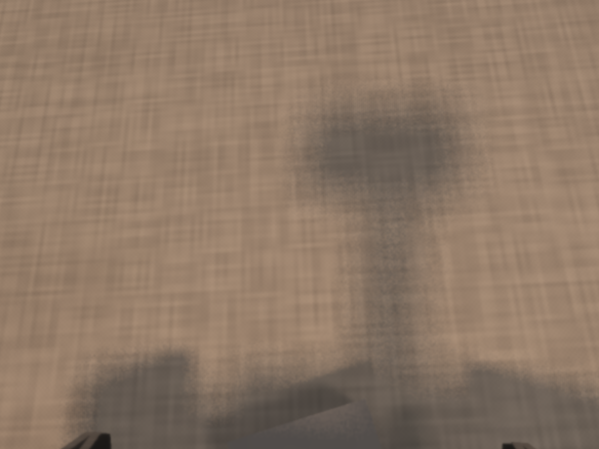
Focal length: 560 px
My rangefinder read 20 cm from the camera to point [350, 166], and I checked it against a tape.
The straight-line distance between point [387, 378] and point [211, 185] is 9 cm.
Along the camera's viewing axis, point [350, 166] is 20 cm out.
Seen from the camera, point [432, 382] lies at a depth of 17.1 cm.
